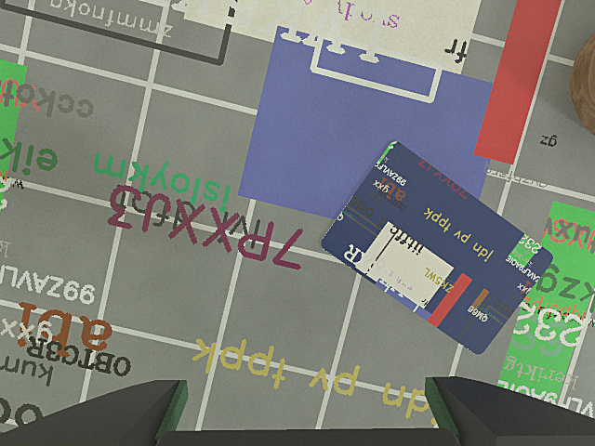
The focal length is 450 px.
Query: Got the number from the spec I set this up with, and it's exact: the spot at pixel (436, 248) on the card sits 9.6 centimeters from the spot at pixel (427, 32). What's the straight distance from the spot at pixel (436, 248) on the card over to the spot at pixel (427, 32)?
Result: 9.6 centimeters.
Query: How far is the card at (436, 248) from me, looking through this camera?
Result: 20.6 centimeters.
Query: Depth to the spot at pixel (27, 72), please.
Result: 19.4 centimeters.
